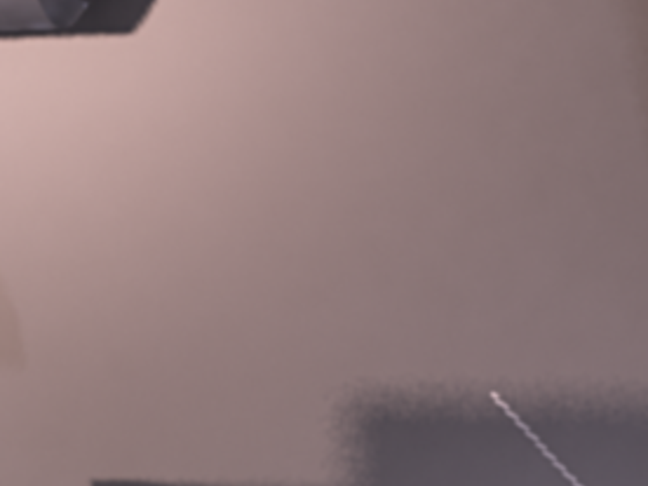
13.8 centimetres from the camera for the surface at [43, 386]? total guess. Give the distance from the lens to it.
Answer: 11.2 centimetres
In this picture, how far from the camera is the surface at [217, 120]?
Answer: 10.2 centimetres
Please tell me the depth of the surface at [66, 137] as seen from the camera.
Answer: 10.4 centimetres
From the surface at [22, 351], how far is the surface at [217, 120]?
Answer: 3.6 centimetres
